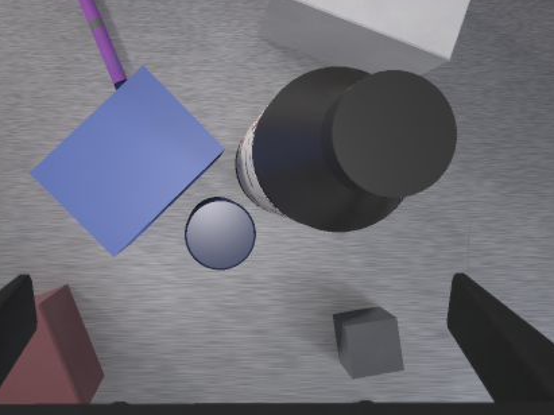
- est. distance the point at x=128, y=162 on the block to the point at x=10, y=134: 95 mm.
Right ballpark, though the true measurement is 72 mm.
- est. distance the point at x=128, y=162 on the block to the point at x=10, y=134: 72 mm.
